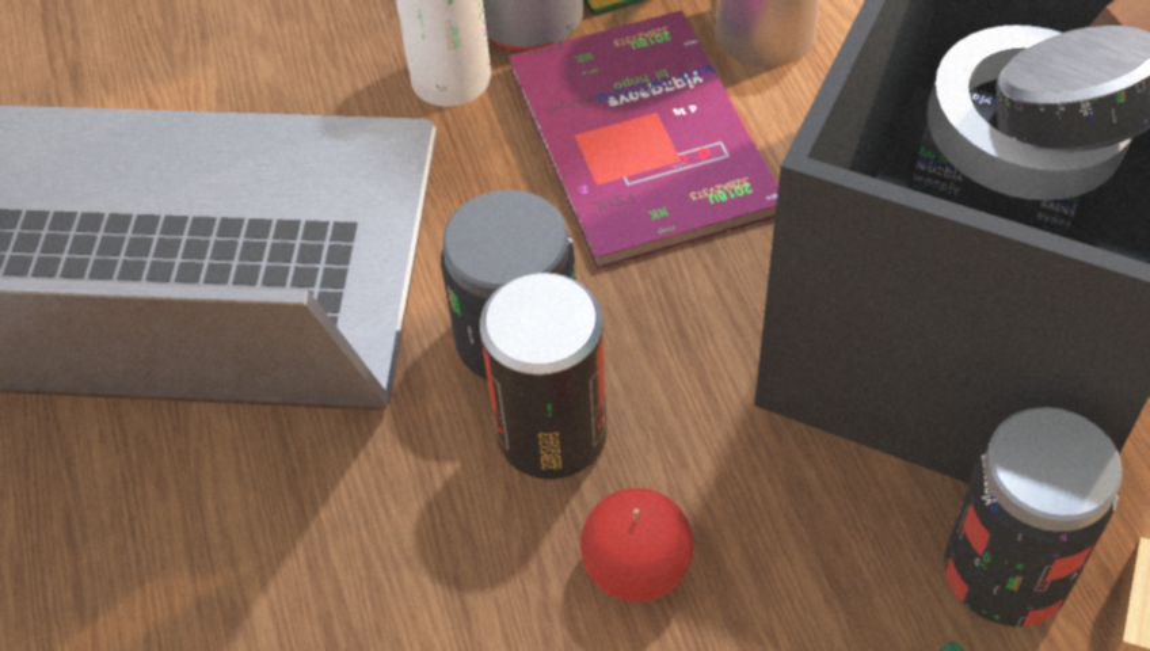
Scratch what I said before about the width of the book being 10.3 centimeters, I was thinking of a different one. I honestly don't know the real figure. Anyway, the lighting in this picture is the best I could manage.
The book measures 13.4 centimeters across.
